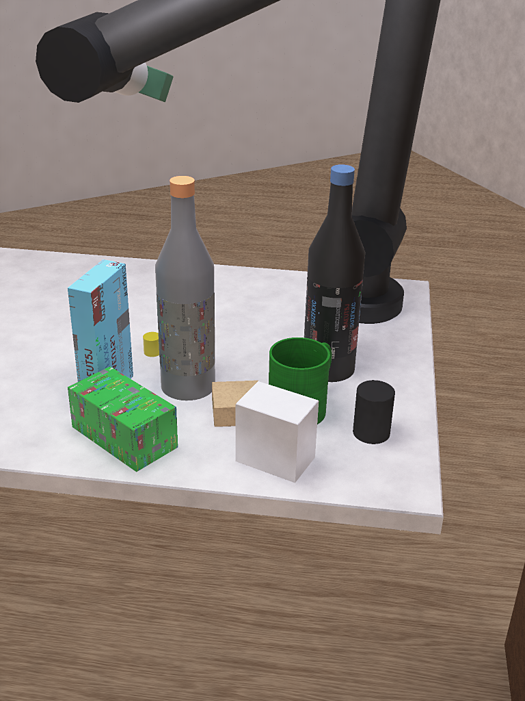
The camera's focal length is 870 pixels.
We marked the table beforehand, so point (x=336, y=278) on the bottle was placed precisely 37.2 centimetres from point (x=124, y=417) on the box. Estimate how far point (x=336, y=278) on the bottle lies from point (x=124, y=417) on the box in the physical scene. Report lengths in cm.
Based on your figure, 37.2 centimetres.
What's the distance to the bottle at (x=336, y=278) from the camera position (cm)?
The depth is 128.1 centimetres.
